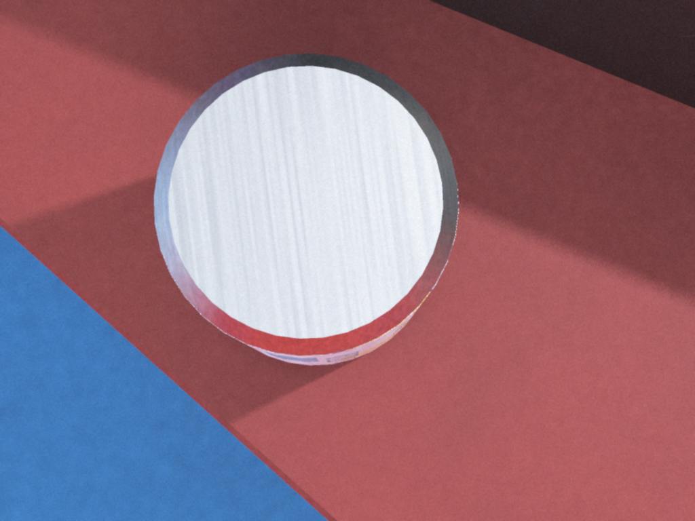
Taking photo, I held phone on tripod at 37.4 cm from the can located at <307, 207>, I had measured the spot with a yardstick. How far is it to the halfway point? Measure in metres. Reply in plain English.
Going by the figure you gave, it's 0.187 m.
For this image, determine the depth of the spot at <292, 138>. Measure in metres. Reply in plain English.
It's 0.375 m away.
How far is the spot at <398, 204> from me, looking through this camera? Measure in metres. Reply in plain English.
The depth is 0.374 m.
